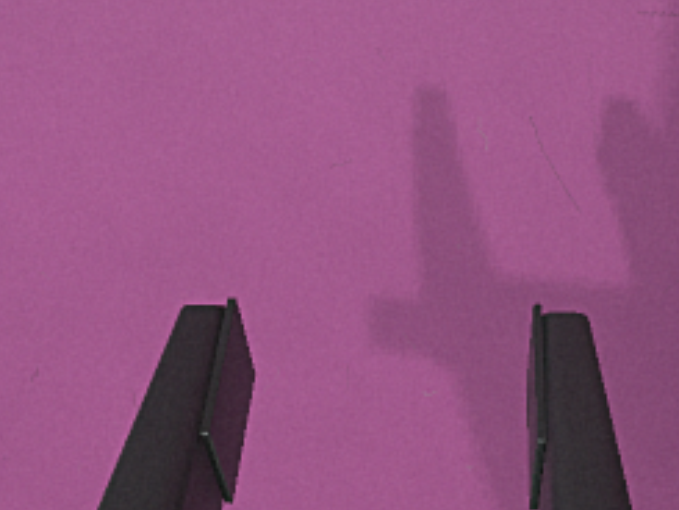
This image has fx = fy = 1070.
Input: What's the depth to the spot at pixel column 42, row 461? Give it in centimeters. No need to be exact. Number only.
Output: 34
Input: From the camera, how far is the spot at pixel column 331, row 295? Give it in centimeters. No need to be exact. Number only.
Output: 28
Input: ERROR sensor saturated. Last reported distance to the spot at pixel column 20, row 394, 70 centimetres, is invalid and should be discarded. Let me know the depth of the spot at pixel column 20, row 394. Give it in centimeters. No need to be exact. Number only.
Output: 33
